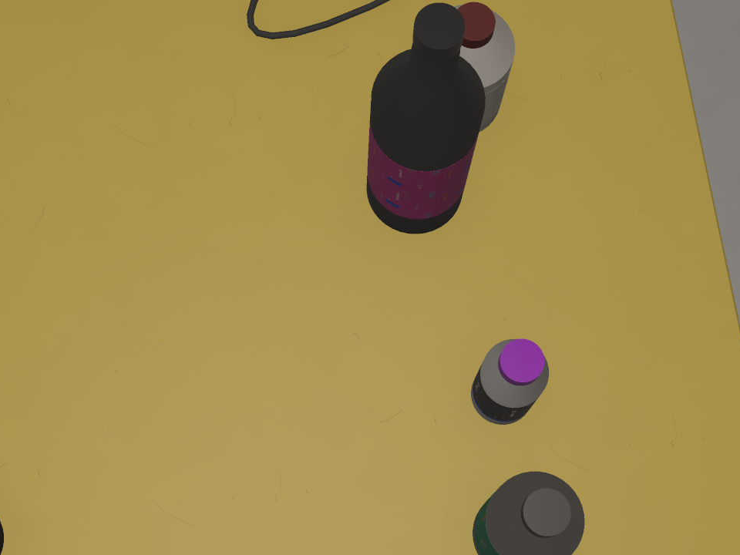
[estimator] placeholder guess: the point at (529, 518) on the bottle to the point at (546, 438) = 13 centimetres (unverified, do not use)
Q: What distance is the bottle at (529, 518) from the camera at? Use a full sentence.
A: The z-distance from the camera to the bottle at (529, 518) is 90.1 centimetres.
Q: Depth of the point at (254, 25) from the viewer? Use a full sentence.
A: In camera coordinates, the point at (254, 25) has a depth of 116.2 centimetres.
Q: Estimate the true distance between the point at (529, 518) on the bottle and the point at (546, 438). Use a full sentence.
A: Measured point to point, the point at (529, 518) on the bottle and the point at (546, 438) are 18.9 centimetres apart.
